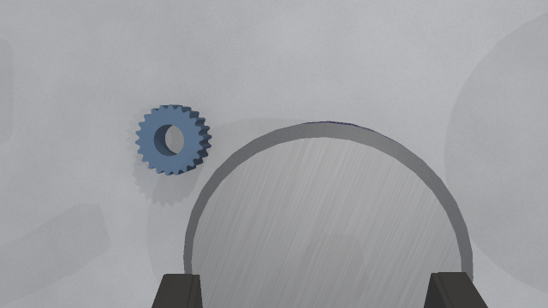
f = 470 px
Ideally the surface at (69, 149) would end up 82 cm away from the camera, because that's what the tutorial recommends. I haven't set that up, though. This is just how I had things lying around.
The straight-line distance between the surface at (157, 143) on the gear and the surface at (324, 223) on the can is 7 cm.
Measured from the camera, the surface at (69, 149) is 18.1 cm away.
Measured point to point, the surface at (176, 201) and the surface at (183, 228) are 1 cm apart.
